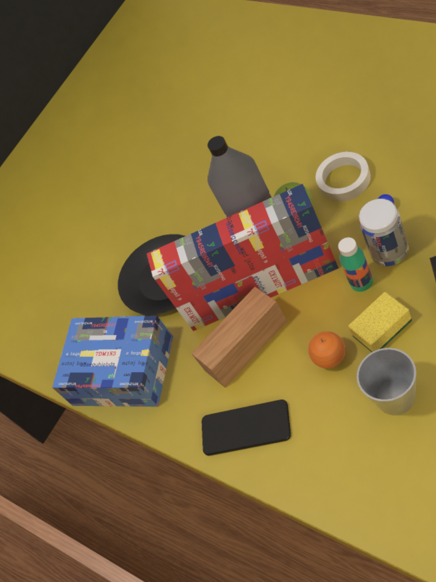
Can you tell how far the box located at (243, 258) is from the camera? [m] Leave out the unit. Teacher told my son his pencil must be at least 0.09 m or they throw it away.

1.49

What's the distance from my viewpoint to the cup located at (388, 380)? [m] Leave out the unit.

1.42

